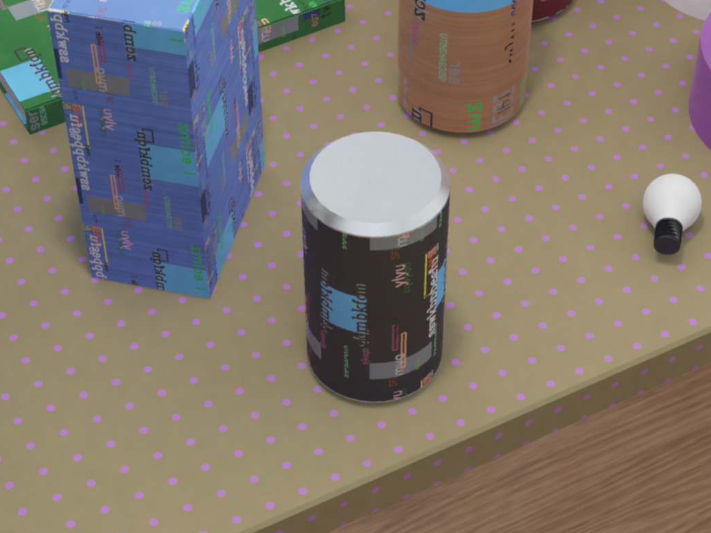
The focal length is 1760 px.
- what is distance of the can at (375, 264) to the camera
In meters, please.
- 0.769 m
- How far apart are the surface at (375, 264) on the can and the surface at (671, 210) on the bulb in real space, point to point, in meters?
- 0.202 m
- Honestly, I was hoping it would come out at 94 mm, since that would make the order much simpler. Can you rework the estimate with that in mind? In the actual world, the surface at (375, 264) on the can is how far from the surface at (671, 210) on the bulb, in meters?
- 0.202 m
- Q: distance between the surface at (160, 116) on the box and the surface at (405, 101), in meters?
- 0.207 m
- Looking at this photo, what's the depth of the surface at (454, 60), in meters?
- 0.929 m
